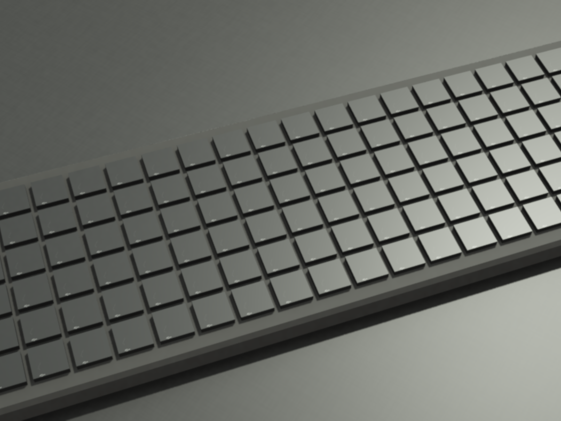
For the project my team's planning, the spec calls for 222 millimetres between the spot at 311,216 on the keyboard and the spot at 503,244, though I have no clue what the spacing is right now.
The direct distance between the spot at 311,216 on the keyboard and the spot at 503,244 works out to 95 millimetres.
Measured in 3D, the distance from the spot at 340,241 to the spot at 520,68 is 158 millimetres.
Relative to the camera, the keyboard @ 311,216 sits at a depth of 504 millimetres.
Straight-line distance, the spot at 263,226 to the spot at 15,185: 129 millimetres.
